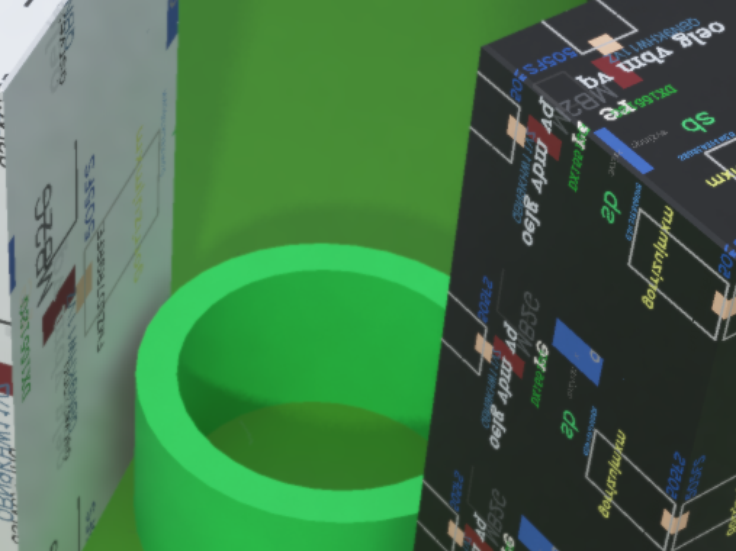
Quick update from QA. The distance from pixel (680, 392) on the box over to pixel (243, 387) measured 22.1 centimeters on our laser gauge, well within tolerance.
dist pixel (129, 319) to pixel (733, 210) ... 21.4 centimeters
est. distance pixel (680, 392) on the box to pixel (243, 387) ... 22.1 centimeters
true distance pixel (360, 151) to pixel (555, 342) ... 27.2 centimeters
